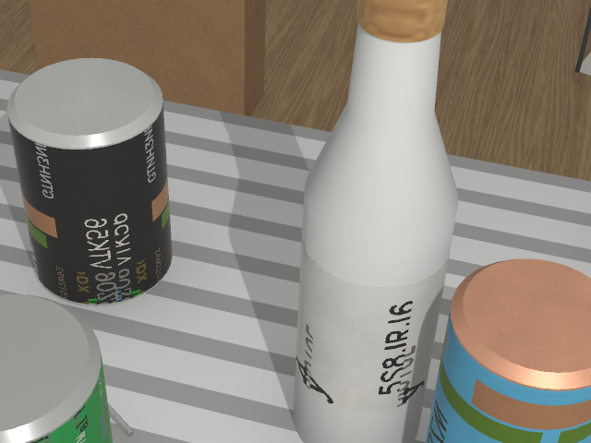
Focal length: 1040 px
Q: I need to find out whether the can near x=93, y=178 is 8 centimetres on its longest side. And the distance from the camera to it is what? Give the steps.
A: Physical size ~ 12.6 cm
Opposite edges: (76, 59), (120, 302)
Apparent size = sqrt((120 - 76)**2 + (302 - 59)**2) = 247 px
Depth = focal length * physical size / apparent size = 1040 * 12.6 / 247 = 53.1 cm
